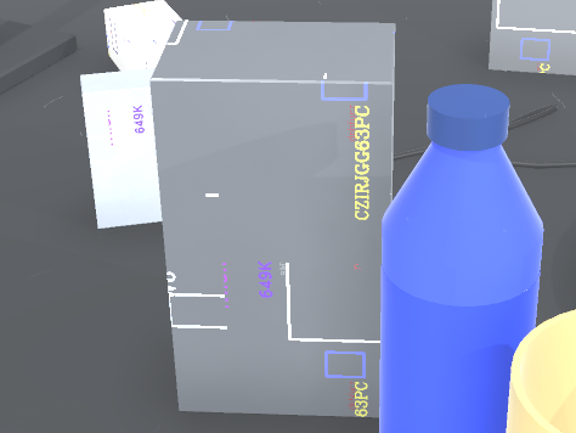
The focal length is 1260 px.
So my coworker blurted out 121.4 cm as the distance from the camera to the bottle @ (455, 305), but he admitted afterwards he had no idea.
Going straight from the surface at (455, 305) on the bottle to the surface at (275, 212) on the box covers 9.4 cm.
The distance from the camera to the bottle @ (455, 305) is 47 cm.
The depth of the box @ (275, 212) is 52.4 cm.
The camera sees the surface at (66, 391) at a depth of 59.9 cm.
